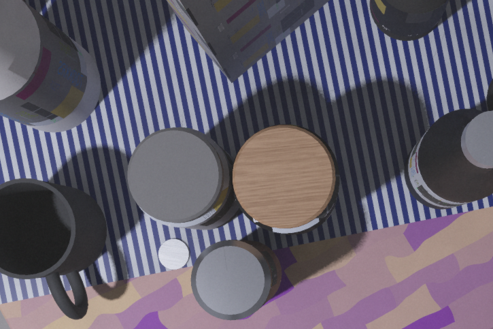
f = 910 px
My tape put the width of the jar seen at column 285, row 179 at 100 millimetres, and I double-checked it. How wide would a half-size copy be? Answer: 50 millimetres.
